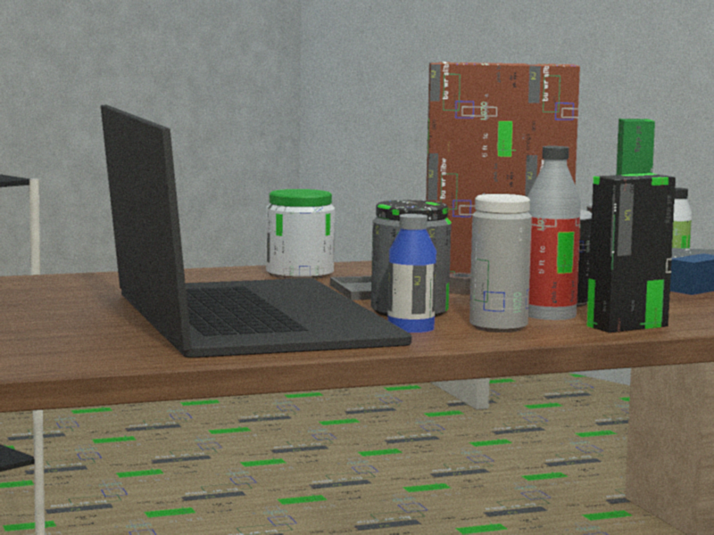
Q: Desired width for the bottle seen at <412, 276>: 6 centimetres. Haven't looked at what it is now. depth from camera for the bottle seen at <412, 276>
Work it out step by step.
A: Physical span ≈ 4.9 cm
Edges: (389, 272), (435, 273)
Span in pixels = √((435 - 389)² + (273 - 272)²) = 46 px
Focal length ≈ 1570 px
Depth = focal length × physical span / span in pixels = 1570 × 4.9 / 46 = 167.2 cm
